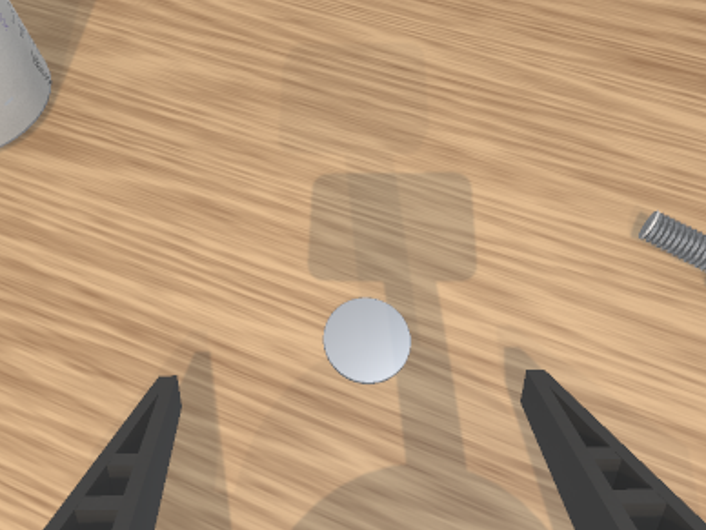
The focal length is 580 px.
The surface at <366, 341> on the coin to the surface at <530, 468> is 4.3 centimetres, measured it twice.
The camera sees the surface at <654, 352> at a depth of 14.3 centimetres.
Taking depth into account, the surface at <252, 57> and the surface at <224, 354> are 9.2 centimetres apart.
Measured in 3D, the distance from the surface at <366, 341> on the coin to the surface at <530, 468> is 4.3 centimetres.
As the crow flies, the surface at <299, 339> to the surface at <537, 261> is 6.2 centimetres.
